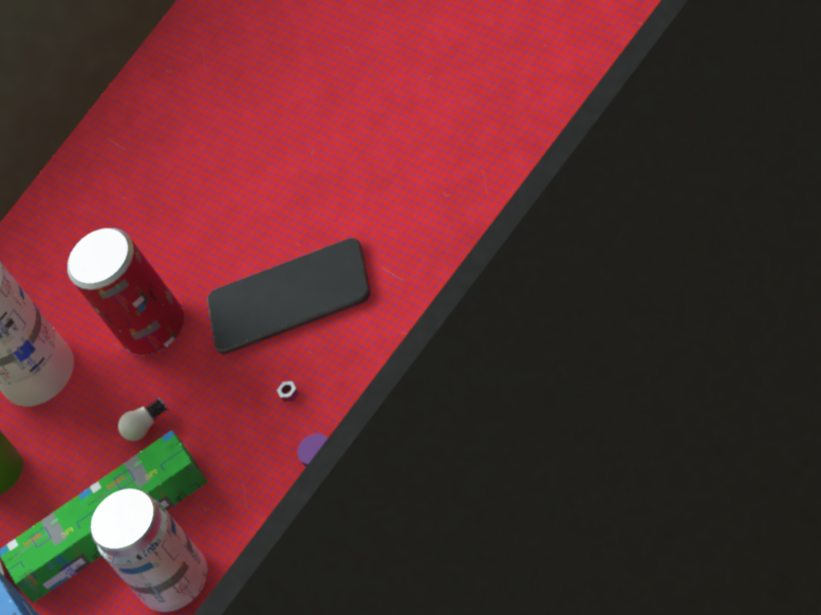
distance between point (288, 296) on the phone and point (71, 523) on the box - 0.29 m
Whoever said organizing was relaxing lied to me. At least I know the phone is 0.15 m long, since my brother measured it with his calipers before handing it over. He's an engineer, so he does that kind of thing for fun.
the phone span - 0.15 m
